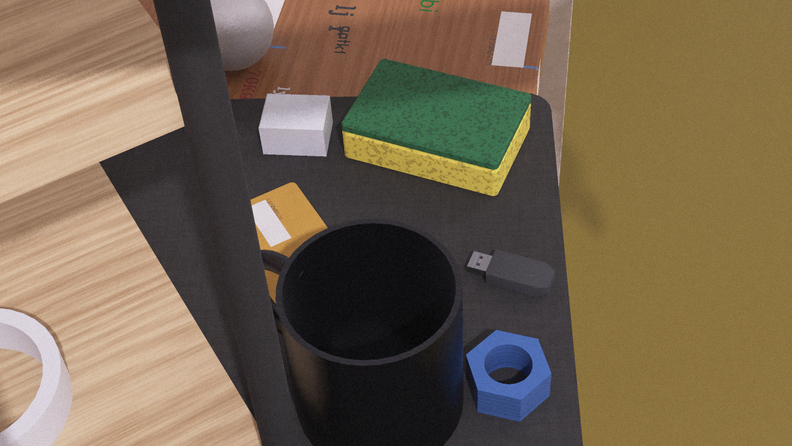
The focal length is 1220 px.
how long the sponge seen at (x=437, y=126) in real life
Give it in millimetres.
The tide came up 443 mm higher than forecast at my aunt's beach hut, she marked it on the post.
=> 104 mm
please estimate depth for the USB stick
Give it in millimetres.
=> 670 mm
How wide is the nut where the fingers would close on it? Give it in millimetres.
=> 43 mm
